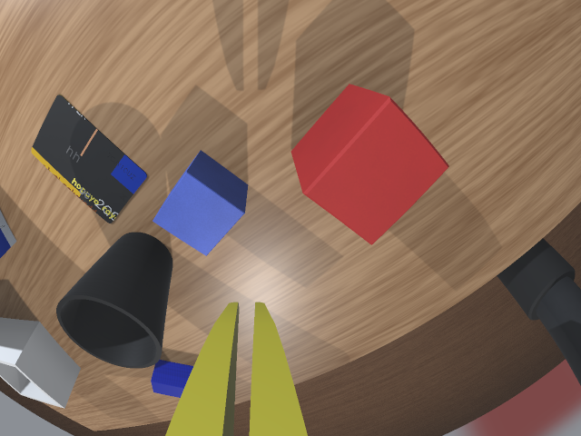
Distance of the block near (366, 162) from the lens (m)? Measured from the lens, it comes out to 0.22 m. 0.22 m
